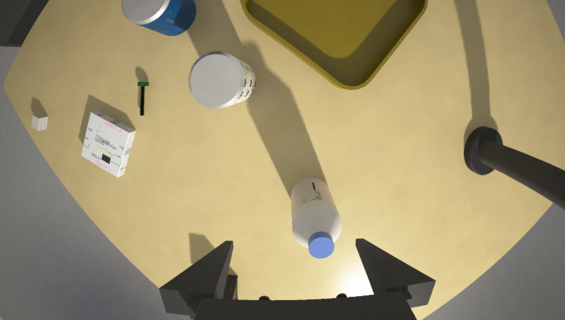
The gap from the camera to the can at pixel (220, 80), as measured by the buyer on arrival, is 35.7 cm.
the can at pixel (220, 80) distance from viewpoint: 35.7 cm.
